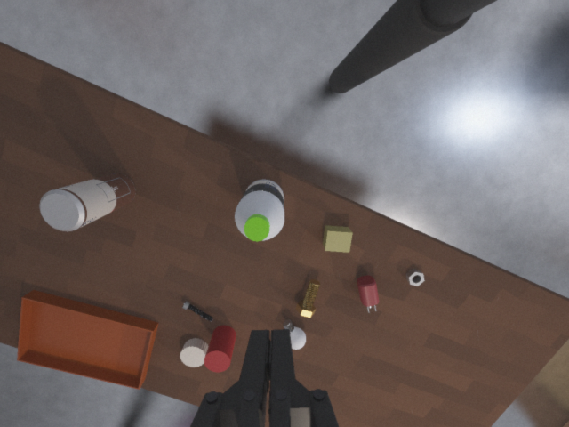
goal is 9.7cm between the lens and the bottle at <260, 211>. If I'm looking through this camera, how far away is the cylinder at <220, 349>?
Looks like 48.8cm.
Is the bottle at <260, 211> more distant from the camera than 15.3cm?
yes
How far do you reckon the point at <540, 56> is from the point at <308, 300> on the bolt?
About 125.3cm, straight-line.
